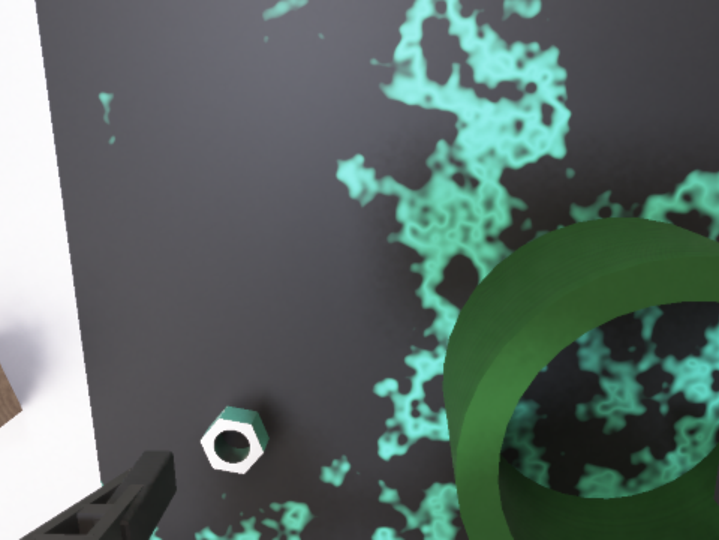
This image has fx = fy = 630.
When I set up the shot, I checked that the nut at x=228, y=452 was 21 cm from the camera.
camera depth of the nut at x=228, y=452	21 cm
